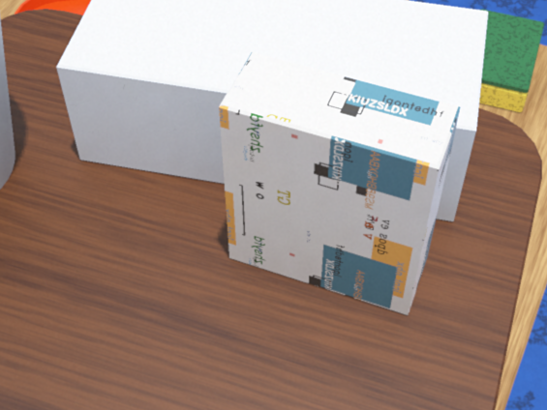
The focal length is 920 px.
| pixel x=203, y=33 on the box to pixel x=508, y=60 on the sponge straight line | 50.2cm |
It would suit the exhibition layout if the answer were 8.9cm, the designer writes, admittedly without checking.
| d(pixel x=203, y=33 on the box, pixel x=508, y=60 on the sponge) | 50.2cm |
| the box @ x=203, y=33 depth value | 34.4cm |
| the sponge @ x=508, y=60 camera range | 78.7cm |
